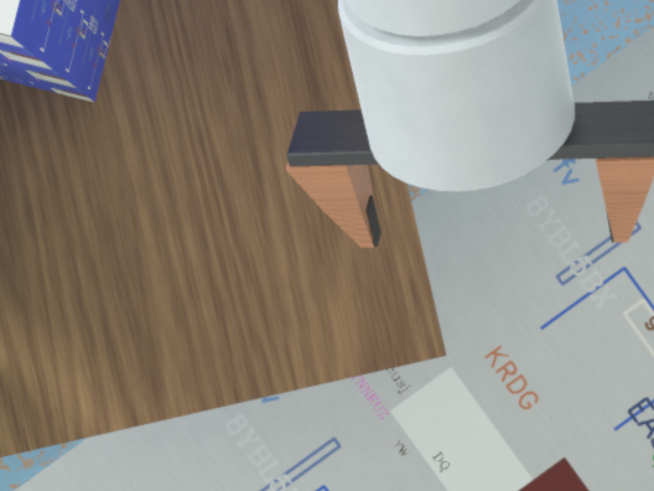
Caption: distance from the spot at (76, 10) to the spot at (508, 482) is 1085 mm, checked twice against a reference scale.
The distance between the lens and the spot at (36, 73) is 1053 mm.
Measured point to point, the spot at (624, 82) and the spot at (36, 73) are 1059 mm apart.
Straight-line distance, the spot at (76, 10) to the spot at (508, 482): 1085 mm.
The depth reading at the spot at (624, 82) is 2053 mm.
